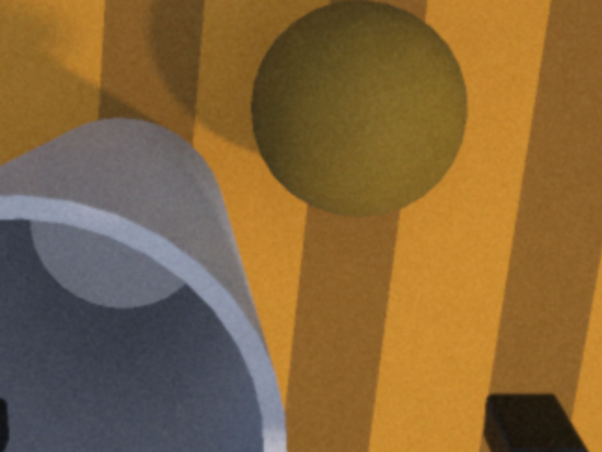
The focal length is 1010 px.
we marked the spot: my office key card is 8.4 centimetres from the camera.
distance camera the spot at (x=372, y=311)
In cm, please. 25 centimetres
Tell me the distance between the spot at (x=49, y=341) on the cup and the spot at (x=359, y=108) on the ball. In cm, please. 8 centimetres
